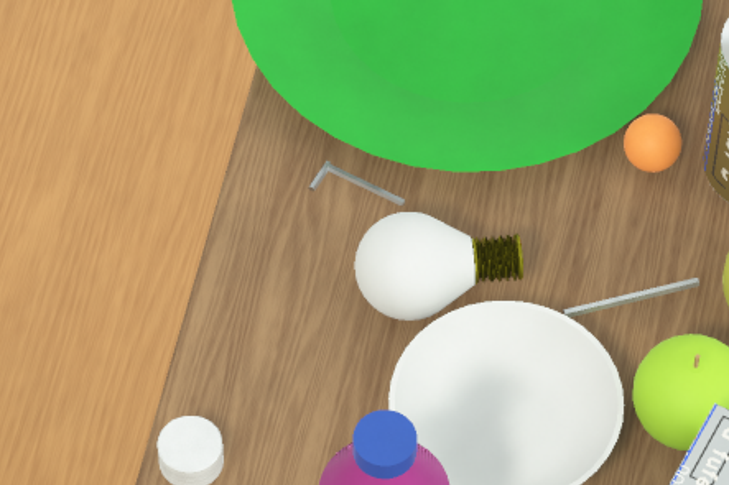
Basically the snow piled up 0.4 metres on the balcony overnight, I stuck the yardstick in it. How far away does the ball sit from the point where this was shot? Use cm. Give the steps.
Physical size ≈ 3.0 cm
Edges: (624, 143), (680, 143)
Apparent size = 680 - 624 = 56 px
Focal length ≈ 3630 px
Distance = focal length · physical size / apparent size = 3630 · 3.0 / 56 = 194.5 cm
